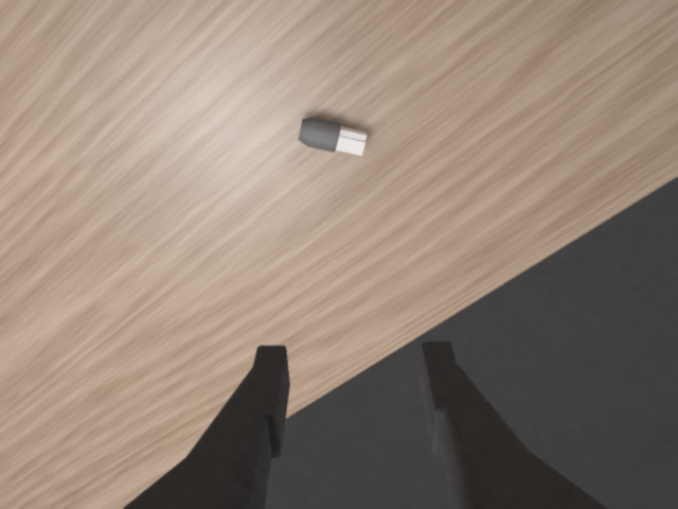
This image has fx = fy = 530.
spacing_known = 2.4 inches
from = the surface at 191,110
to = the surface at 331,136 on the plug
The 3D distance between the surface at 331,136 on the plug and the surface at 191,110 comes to 2.4 inches.
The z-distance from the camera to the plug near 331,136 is 8.7 inches.
